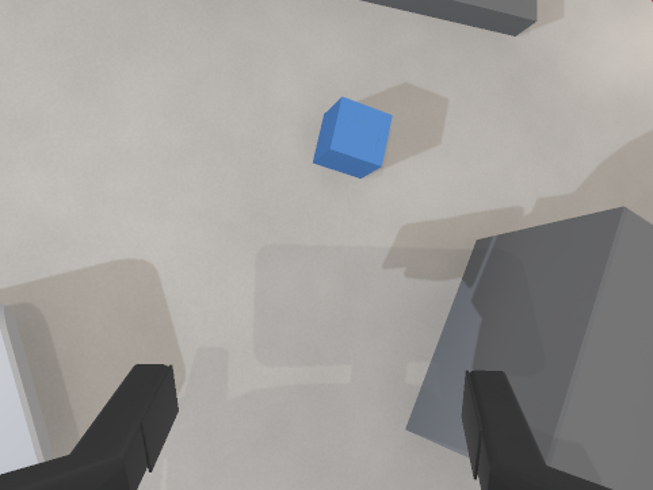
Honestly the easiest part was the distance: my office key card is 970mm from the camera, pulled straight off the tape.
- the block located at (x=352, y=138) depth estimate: 187mm.
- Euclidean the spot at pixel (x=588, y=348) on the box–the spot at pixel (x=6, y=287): 151mm.
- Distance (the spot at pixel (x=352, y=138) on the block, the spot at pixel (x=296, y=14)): 52mm.
